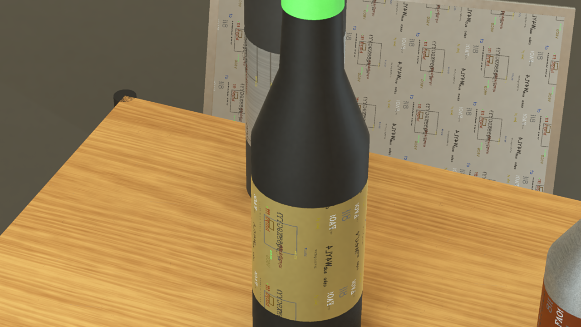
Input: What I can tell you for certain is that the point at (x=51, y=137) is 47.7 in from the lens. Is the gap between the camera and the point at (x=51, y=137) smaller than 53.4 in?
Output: Yep
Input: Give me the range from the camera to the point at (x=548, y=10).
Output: 42.1 in
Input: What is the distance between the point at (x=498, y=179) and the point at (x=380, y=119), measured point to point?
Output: 3.9 in
